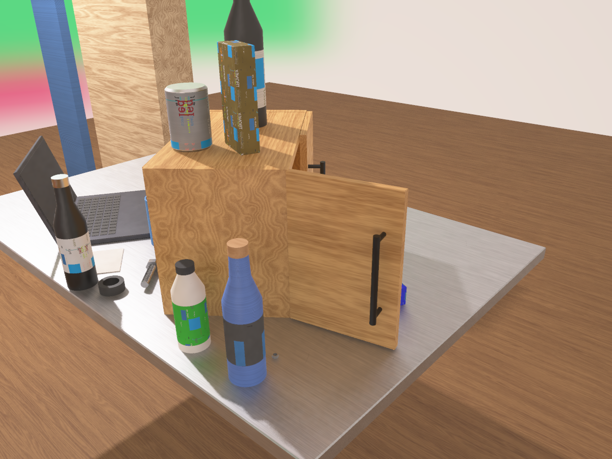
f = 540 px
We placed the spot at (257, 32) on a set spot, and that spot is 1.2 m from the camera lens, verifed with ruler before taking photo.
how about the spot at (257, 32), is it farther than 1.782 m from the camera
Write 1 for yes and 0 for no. 0
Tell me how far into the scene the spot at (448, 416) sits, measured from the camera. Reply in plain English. The range from the camera to the spot at (448, 416) is 2.012 m.
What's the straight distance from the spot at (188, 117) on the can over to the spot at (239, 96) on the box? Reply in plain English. Going straight from the spot at (188, 117) on the can to the spot at (239, 96) on the box covers 0.117 m.
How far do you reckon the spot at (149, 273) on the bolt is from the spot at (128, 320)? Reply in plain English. Taking depth into account, the spot at (149, 273) on the bolt and the spot at (128, 320) are 0.161 m apart.
